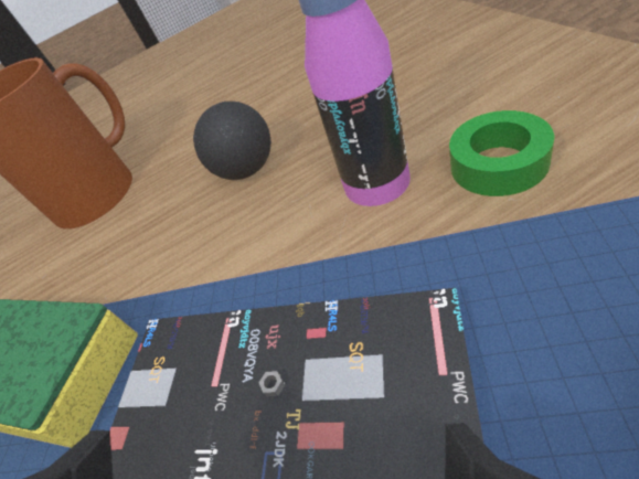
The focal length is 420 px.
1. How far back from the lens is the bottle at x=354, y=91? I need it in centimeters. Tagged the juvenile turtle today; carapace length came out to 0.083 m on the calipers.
20.9 centimeters
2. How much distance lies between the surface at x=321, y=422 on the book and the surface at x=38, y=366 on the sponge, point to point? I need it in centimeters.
14.8 centimeters
